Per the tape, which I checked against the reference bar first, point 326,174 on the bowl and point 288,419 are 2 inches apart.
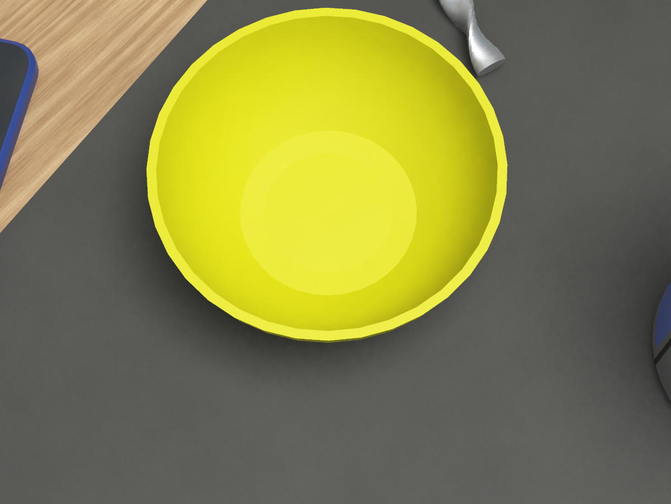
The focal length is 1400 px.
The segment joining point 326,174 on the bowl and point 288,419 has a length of 2 inches.
